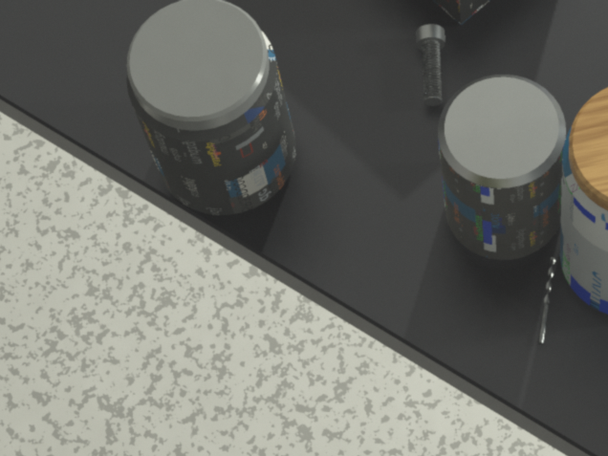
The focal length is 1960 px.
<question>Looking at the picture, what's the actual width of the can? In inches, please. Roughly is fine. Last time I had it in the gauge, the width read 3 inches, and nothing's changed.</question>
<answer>3 inches</answer>
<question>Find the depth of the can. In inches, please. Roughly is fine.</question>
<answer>The camera is 48 inches from the can.</answer>
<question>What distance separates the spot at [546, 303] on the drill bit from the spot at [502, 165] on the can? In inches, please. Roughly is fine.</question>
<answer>Straight line: 5 inches.</answer>
